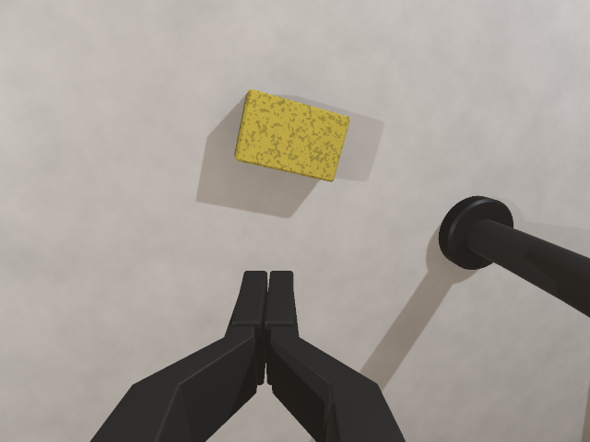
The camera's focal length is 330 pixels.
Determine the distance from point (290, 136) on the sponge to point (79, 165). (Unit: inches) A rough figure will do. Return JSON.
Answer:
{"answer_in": 8}
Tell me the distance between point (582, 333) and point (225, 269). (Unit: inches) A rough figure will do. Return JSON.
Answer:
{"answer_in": 22}
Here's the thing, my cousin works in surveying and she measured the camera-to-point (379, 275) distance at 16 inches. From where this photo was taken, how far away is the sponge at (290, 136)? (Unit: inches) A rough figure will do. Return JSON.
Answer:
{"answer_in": 12}
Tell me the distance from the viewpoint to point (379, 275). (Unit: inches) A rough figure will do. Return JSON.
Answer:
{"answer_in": 16}
